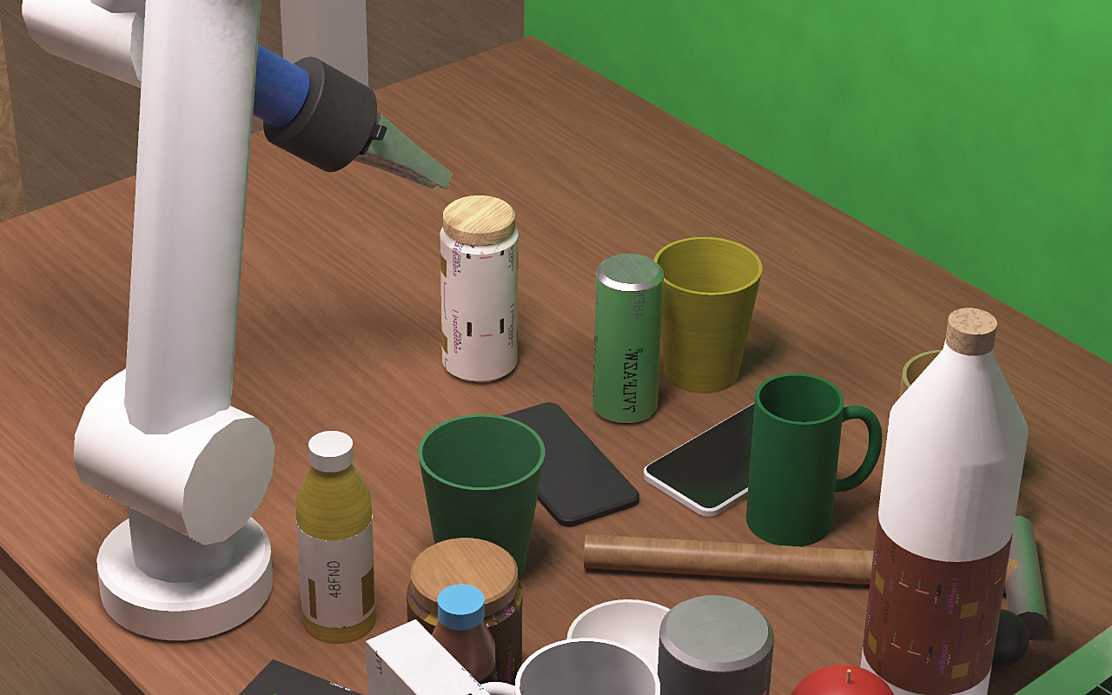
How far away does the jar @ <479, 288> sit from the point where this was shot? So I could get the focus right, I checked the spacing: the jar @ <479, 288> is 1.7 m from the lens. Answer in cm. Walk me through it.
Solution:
Distance = 170.0 cm (given)
Answer: 170.0 cm
